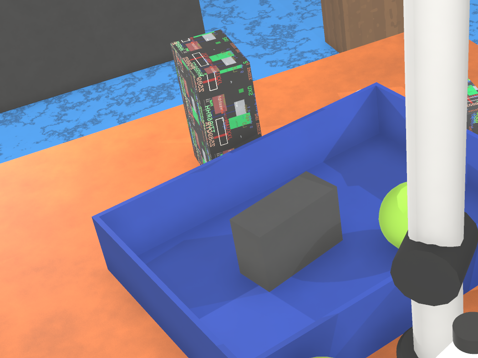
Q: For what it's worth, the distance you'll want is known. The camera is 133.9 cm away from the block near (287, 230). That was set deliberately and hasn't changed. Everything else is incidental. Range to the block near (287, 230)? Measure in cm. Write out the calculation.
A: Depth ≈ 133.9 cm (given)
No estimate is needed, so the answer is 133.9 cm.
